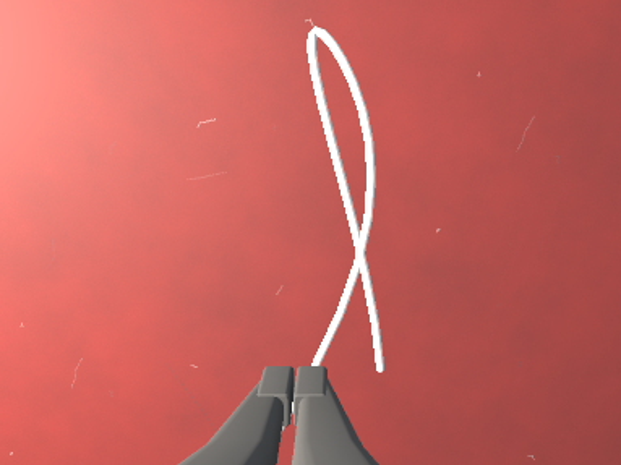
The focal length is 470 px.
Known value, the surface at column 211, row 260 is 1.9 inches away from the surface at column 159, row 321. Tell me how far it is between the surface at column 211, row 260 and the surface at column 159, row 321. 1.9 inches
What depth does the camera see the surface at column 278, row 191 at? 10.3 inches
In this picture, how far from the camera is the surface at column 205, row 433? 11.5 inches
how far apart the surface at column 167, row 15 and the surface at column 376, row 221 5.9 inches
